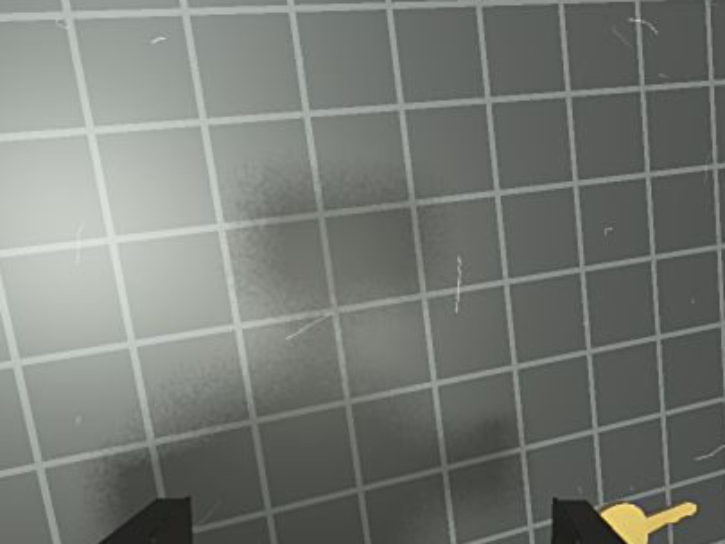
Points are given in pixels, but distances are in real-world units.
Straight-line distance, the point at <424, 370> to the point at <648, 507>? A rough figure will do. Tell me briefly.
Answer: Looks like 11 cm.
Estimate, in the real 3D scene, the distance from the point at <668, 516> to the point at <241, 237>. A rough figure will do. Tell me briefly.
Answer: About 20 cm apart.
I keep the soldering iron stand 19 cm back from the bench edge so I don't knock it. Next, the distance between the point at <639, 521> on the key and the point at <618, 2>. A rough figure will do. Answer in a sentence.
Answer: They're about 19 cm apart.
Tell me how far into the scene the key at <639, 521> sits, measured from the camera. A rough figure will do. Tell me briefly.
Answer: Estimated at 24 cm.
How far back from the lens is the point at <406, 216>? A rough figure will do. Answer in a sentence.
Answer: The point at <406, 216> sits about 21 cm away.
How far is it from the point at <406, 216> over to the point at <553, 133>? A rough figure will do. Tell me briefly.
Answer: Estimated: 6 cm.
